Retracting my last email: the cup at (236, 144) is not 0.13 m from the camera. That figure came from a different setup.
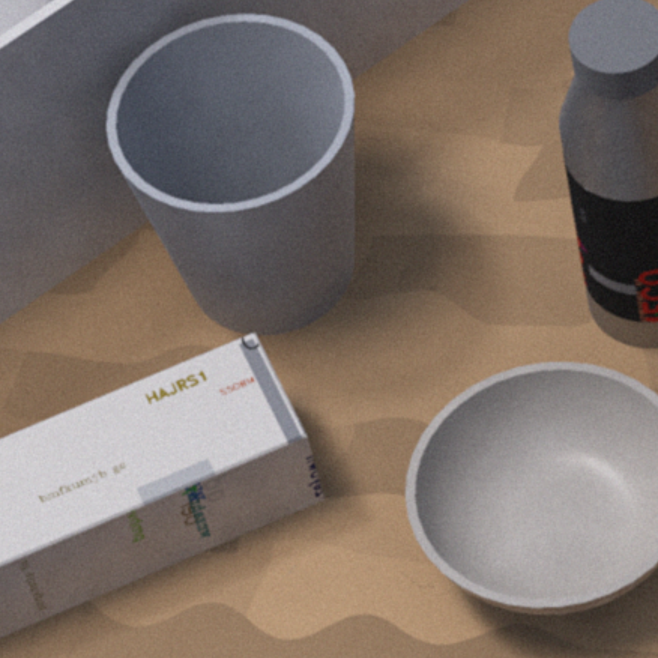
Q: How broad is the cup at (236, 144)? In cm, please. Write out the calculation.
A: Distance from the camera ~ 134.6 cm
Endpoints: (122, 174), (353, 174)
Size in pixels = 353 - 122 = 231 px
Focal length ~ 4240 px
Physical size = distance from the camera * size in pixels / focal length = 134.6 * 231 / 4240 = 7.3 cm
